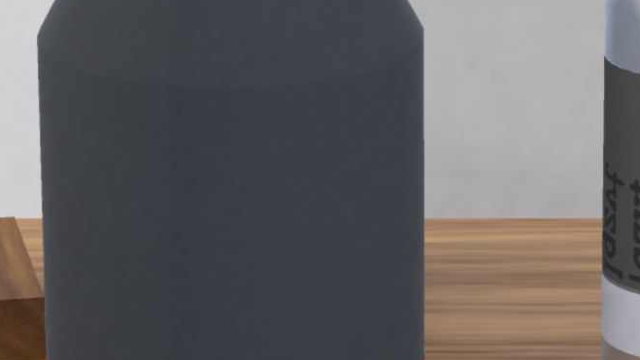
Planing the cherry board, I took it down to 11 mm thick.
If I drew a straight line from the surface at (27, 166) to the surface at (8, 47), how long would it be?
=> 71 mm
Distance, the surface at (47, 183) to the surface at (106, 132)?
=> 32 mm
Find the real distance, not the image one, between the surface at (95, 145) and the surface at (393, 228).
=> 70 mm
